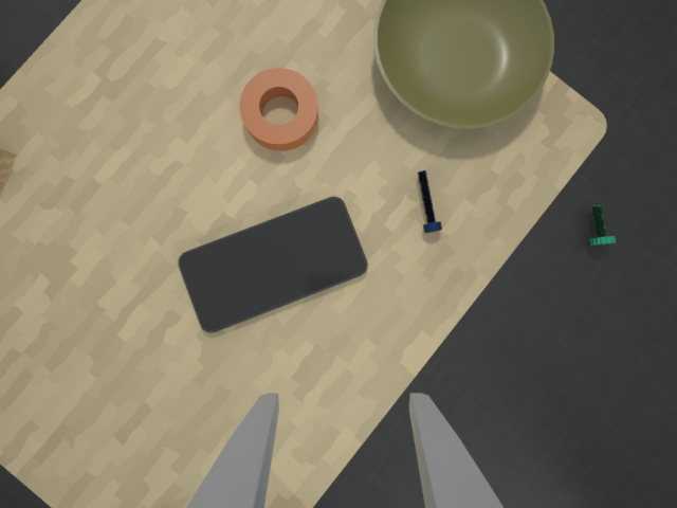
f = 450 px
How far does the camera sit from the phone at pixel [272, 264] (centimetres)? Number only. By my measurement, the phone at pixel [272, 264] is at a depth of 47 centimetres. 47
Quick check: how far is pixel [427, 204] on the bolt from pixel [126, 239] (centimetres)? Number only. 32.3
